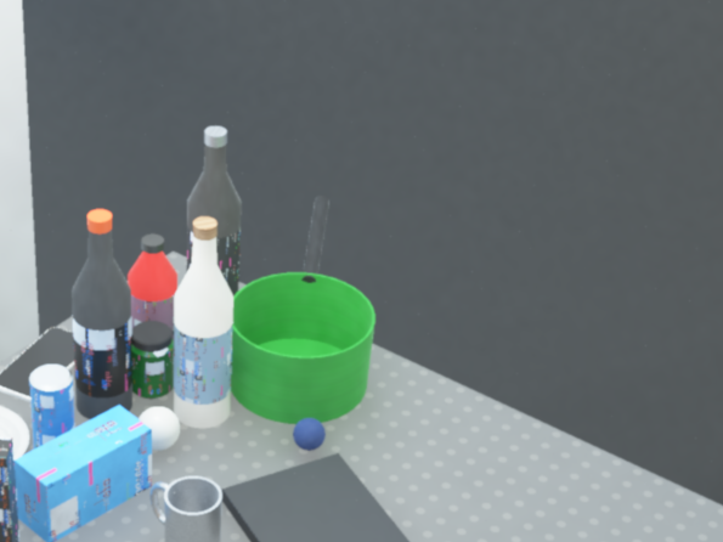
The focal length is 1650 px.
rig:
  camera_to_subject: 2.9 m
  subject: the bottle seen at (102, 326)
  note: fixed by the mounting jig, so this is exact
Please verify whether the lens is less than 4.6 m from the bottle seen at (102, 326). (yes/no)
yes

